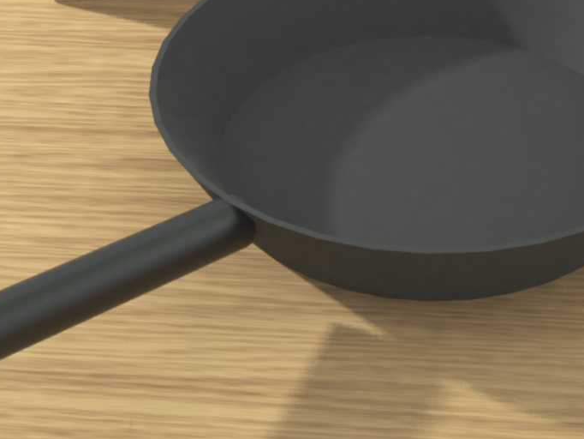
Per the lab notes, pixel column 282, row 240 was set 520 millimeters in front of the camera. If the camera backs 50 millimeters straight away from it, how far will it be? 570 millimeters.
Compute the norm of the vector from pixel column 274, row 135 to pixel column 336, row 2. Around 80 millimeters.
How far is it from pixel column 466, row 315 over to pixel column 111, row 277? Around 127 millimeters.
